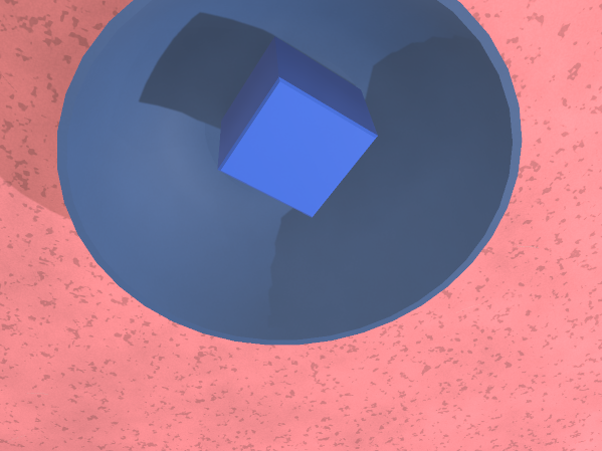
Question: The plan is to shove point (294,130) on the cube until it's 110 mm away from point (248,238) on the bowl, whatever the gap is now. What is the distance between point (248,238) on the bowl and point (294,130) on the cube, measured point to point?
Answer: 75 mm

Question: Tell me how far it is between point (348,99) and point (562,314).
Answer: 180 mm

